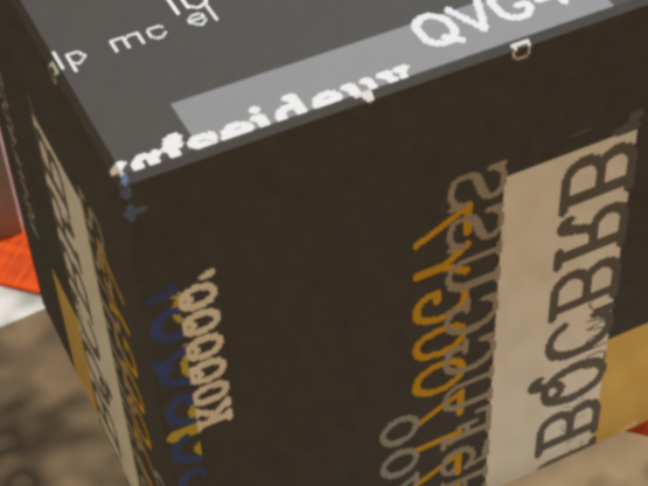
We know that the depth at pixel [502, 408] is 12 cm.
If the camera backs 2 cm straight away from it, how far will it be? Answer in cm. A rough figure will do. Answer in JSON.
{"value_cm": 14}
